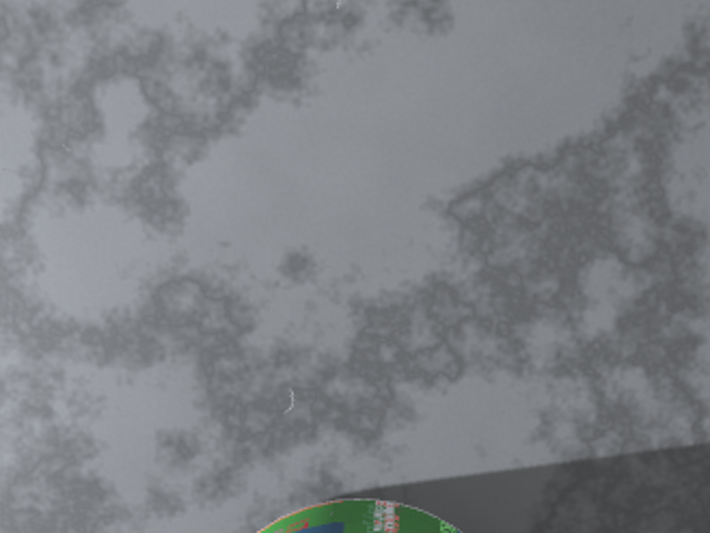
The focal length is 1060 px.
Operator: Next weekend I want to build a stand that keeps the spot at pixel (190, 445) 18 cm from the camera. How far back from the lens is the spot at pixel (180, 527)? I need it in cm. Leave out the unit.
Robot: 24.3
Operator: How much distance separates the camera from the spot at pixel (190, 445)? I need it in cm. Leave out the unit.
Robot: 23.9
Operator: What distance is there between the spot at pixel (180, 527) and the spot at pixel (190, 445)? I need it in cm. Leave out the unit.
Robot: 2
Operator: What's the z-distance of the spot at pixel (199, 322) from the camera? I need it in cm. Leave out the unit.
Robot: 23.4
